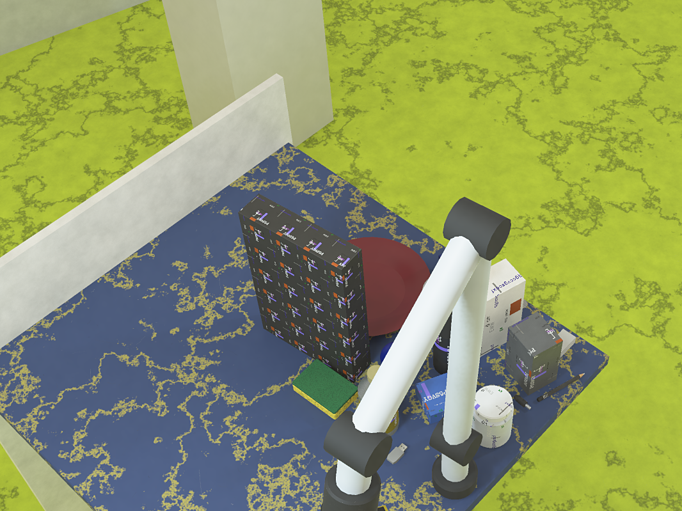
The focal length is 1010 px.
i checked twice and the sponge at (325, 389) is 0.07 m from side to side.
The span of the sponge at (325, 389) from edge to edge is 0.07 m.
